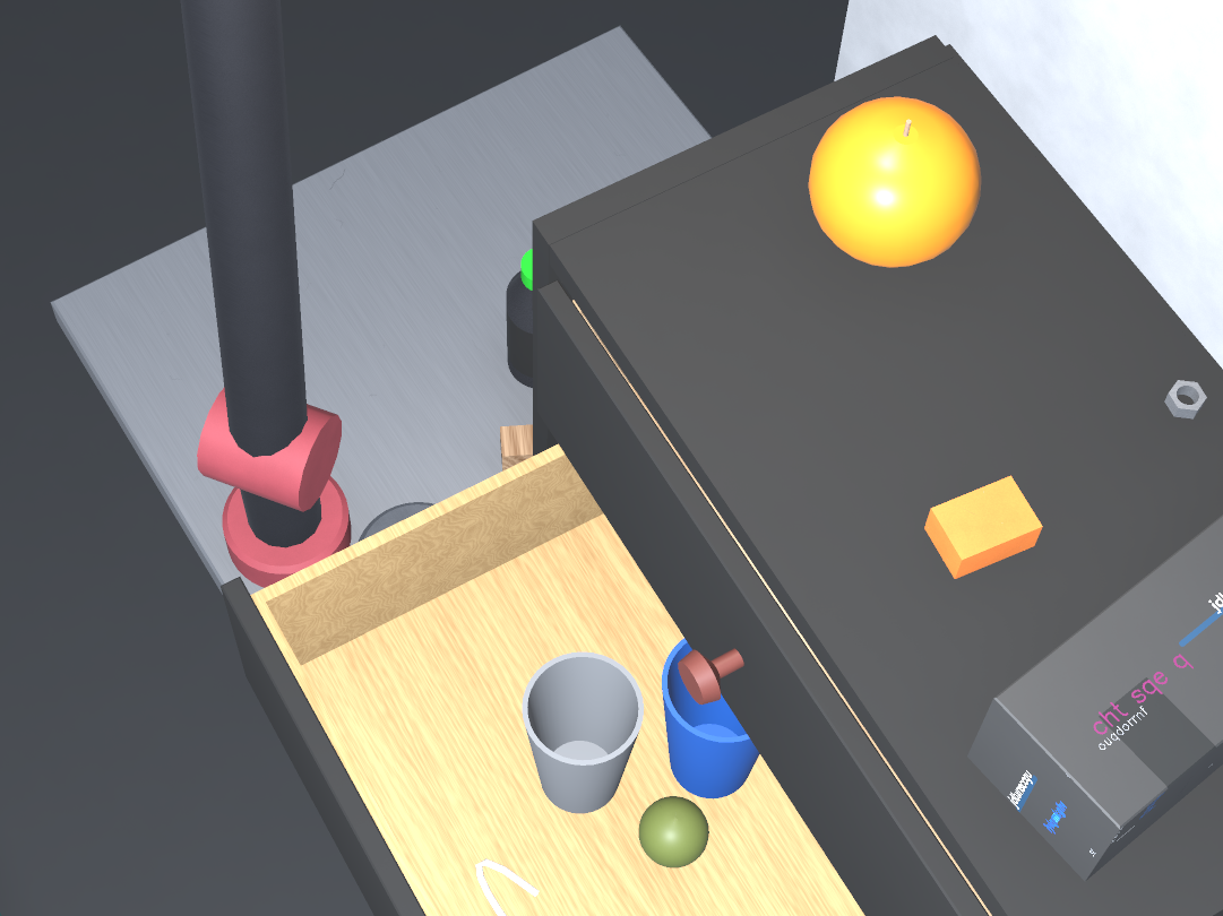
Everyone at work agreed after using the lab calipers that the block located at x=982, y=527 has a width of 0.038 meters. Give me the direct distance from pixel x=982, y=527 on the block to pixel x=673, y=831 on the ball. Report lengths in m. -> 0.247 meters
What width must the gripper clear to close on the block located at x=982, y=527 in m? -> 0.038 meters
